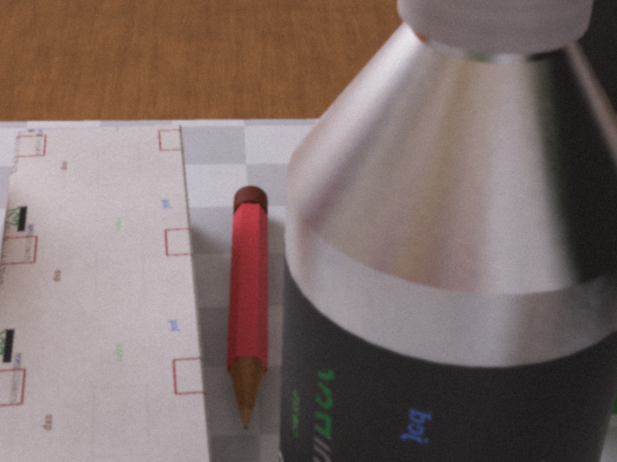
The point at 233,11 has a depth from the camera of 80 inches.
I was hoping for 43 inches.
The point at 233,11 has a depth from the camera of 80 inches.
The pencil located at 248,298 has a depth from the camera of 13 inches.
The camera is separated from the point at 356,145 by 7 inches.
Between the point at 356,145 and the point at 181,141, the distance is 6 inches.
